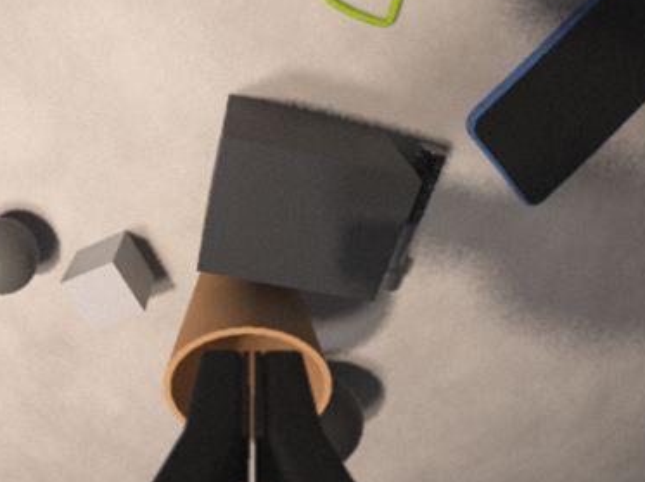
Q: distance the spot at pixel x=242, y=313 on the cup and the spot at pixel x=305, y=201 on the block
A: 51mm
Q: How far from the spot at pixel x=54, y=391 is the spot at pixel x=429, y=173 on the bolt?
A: 291mm
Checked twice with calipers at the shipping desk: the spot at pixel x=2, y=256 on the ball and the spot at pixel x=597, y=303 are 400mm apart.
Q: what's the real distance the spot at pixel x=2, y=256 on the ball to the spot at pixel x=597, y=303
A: 400mm
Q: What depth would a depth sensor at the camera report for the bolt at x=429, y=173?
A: 260mm
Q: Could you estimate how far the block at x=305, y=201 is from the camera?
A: 200mm
